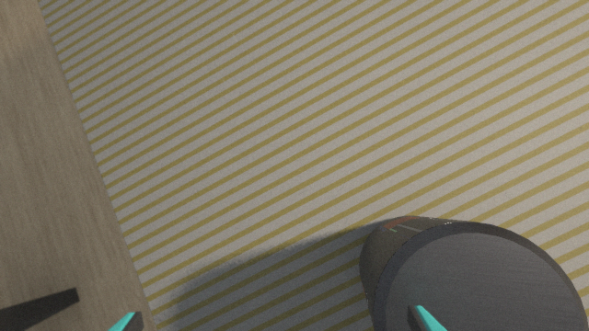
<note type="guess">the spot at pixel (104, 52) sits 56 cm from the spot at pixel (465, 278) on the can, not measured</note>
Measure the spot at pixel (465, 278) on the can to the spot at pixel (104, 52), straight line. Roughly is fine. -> about 34 cm
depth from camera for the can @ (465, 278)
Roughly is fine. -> about 11 cm
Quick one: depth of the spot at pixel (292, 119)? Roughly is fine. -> about 24 cm
